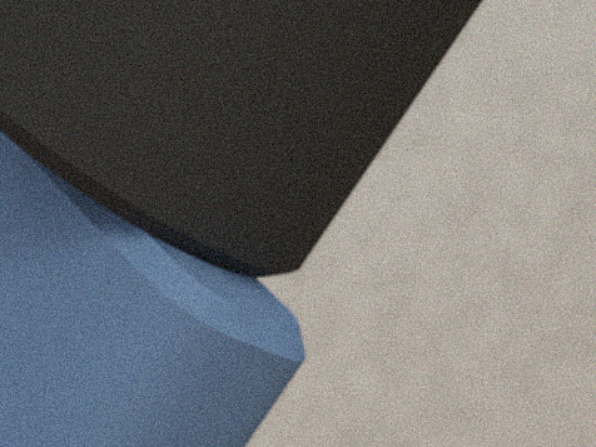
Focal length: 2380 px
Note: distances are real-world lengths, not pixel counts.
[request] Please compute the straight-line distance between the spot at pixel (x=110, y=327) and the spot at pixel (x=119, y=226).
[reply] 1.5 centimeters
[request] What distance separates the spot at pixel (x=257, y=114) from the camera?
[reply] 30.6 centimeters
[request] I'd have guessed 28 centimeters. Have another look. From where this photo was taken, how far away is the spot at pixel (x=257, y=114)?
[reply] 30.6 centimeters
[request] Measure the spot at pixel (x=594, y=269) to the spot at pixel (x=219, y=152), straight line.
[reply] 366.8 centimeters
